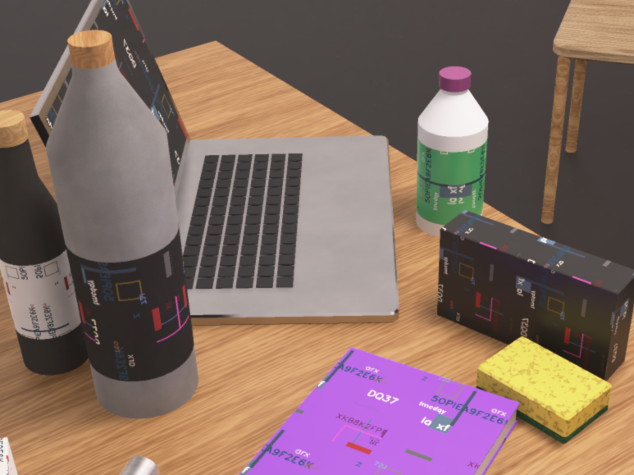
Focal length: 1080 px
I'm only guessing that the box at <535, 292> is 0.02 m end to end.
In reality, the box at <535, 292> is 0.092 m wide.
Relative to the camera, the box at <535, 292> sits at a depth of 0.9 m.
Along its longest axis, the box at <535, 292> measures 0.172 m.
